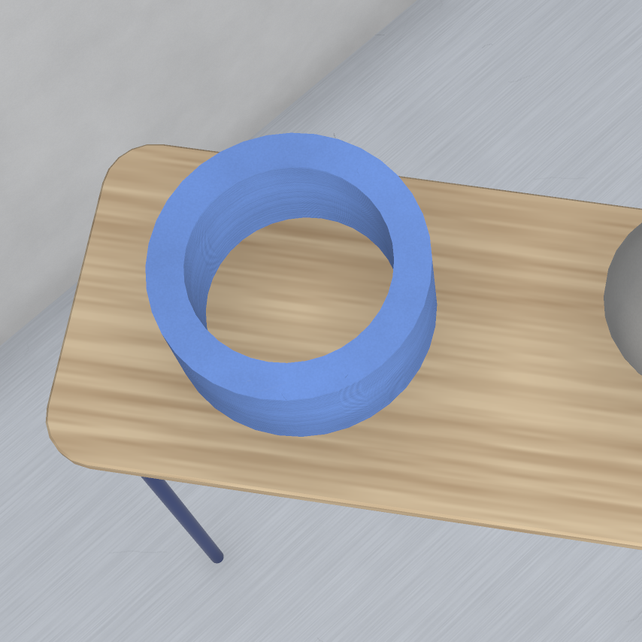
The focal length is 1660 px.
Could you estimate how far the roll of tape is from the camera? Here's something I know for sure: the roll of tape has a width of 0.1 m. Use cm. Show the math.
Real span = 10.0 cm (as stated)
Edges: (149, 301), (432, 269)
Apparent span = sqrt((432 - 149)^2 + (301 - 269)^2) = 285 px
Depth = focal length * real span / apparent span = 1660 * 10.0 / 285 = 58.2 cm
